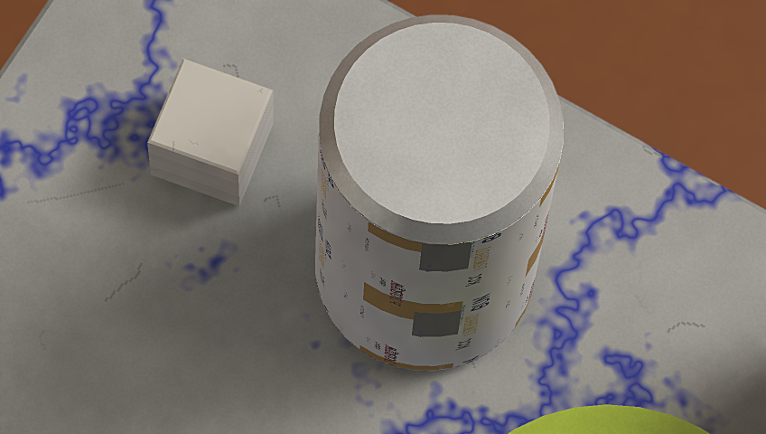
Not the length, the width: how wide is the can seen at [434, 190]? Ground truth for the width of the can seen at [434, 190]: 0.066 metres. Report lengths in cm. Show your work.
Actual size = 6.6 cm (as stated)
Answer: 6.6 cm
